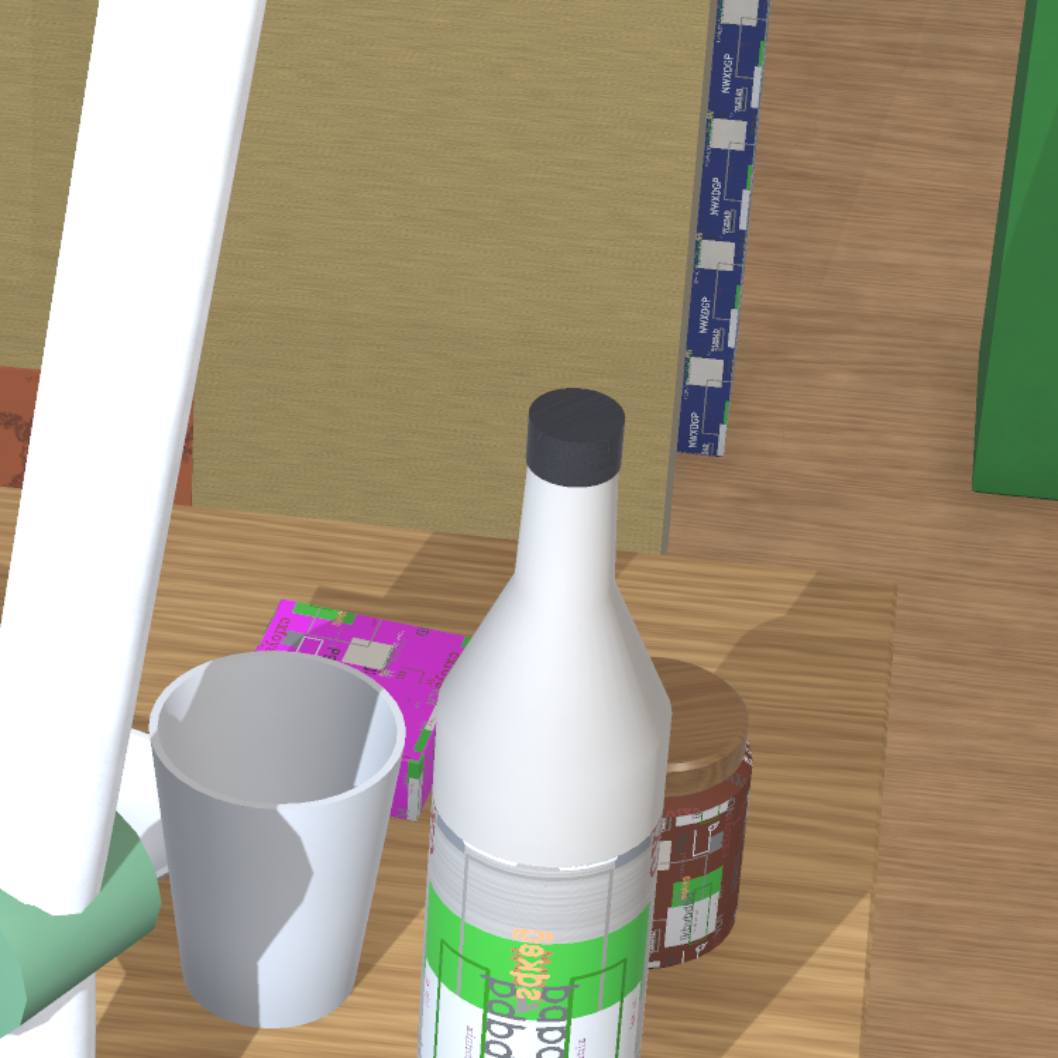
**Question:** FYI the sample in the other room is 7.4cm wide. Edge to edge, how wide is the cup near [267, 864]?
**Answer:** 8cm

